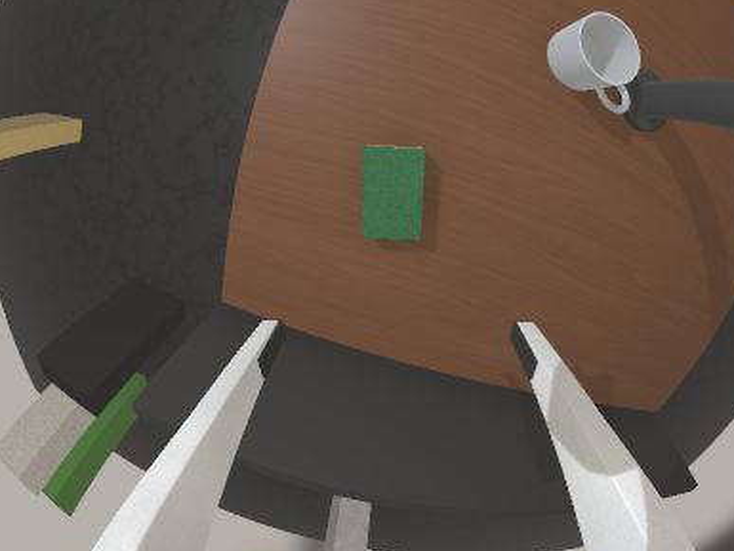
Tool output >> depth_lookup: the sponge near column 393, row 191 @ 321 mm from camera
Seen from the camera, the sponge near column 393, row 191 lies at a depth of 321 mm.
